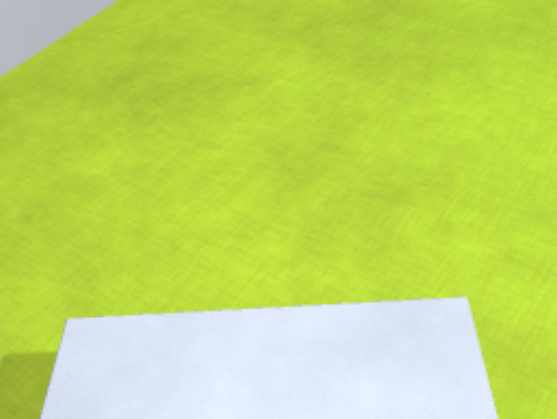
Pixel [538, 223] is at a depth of 30.1 cm.
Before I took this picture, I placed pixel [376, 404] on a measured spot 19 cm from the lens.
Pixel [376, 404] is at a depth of 19 cm.
